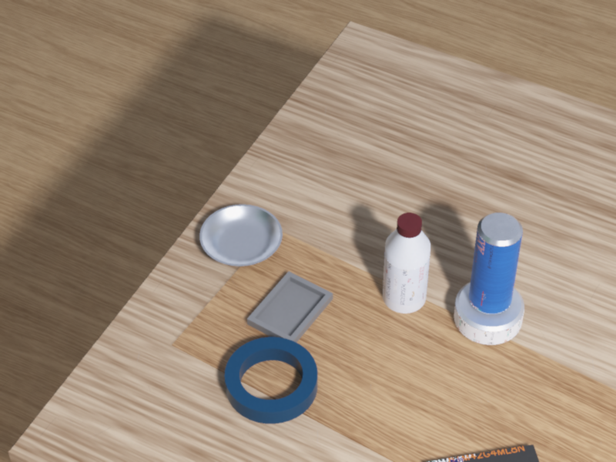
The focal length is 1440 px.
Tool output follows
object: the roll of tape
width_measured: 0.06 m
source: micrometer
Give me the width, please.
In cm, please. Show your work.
Actual size ~ 6.0 cm (as stated)
Answer: 6.0 cm
